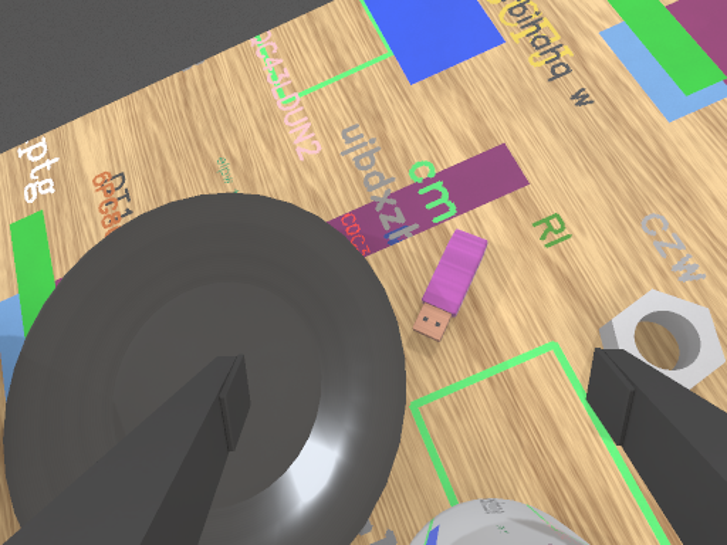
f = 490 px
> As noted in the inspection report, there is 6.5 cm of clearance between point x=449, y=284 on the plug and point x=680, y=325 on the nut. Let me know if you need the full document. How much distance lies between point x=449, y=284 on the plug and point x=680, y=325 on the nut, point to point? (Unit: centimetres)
6.5
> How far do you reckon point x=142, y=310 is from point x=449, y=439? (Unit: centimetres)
11.2
